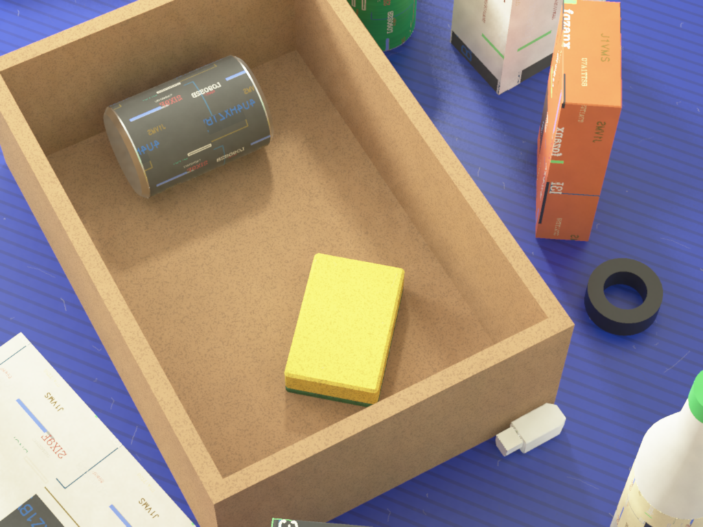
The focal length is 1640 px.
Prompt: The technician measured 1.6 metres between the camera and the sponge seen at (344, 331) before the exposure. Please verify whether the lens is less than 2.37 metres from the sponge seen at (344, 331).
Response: Yes.

